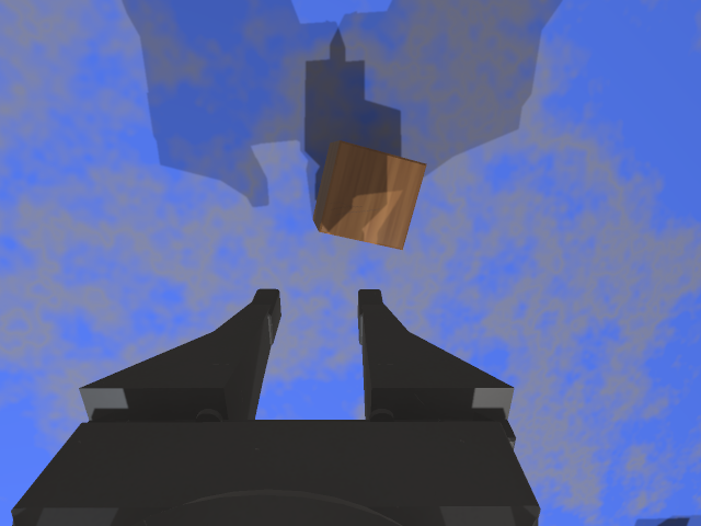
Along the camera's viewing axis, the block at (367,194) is 0.161 m out.
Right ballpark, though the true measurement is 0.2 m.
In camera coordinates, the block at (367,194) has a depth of 0.2 m.
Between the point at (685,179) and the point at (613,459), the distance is 0.233 m.
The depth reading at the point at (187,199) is 0.23 m.
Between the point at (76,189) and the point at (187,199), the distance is 0.058 m.
